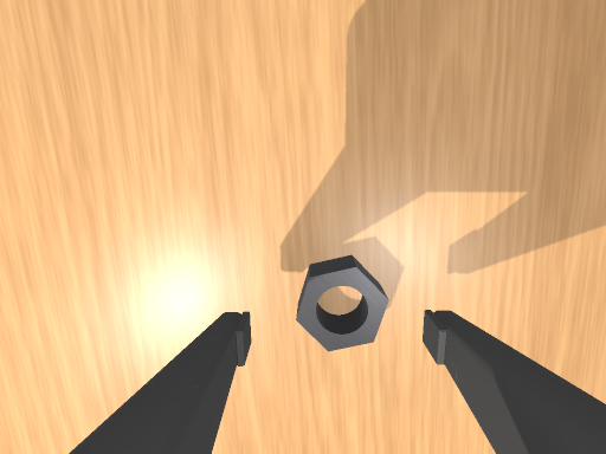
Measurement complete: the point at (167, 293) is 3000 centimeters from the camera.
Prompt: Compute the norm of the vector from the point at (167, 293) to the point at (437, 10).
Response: 15.8 centimeters

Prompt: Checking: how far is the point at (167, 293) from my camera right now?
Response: 3000 centimeters can't be right. It looks like about 15 centimeters.

